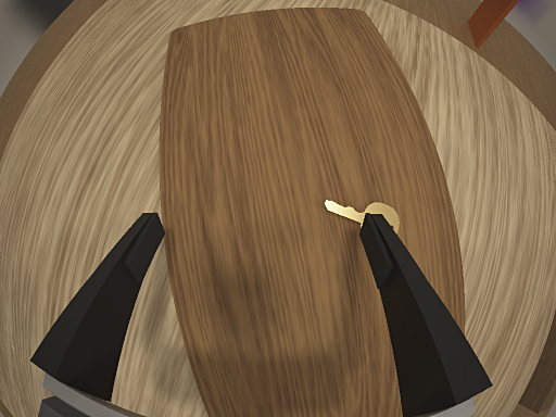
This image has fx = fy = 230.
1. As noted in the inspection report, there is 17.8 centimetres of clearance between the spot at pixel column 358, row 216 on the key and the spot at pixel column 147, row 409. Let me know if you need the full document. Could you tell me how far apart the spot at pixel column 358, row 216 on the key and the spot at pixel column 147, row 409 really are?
17.8 centimetres
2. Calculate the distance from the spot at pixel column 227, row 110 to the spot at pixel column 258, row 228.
Straight line: 6.9 centimetres.
